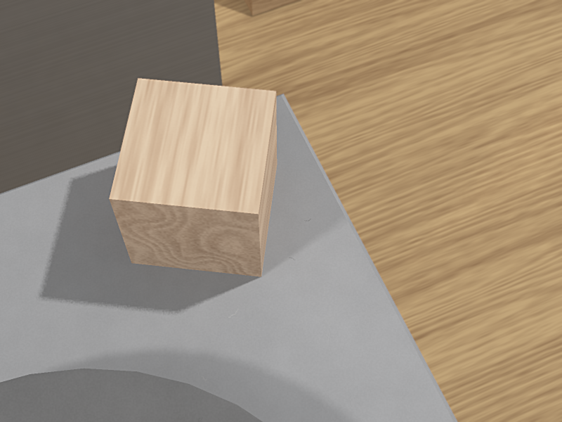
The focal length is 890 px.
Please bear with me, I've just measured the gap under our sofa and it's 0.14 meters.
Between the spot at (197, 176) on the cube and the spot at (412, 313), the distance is 0.936 meters.
